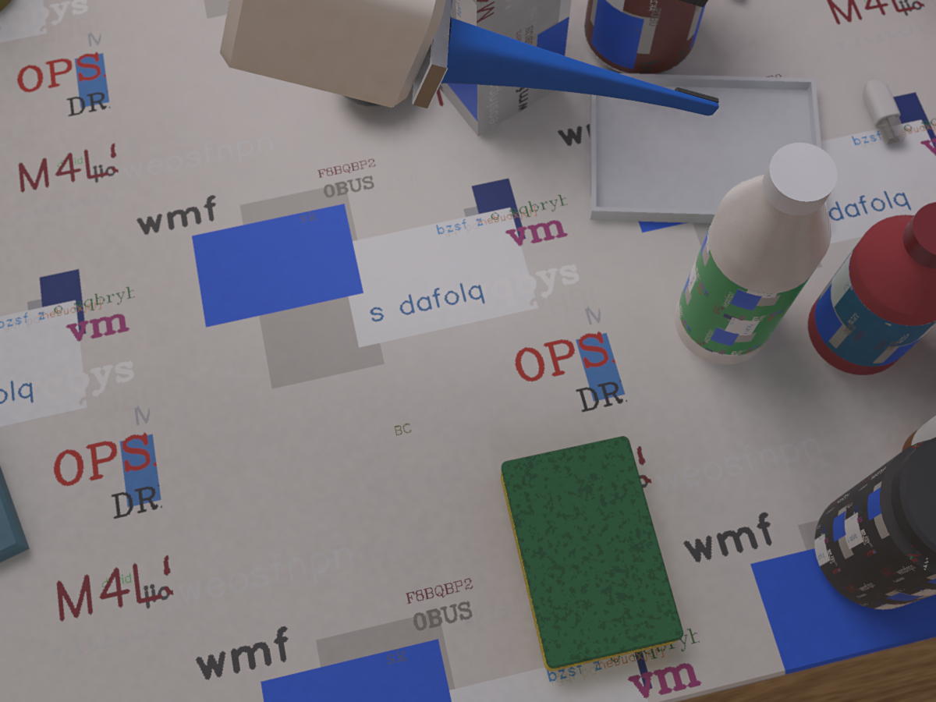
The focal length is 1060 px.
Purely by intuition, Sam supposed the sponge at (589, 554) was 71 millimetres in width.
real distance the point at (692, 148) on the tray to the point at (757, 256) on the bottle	187 millimetres
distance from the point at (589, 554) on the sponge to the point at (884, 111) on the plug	343 millimetres
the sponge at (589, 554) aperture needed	73 millimetres
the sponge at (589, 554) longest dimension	111 millimetres
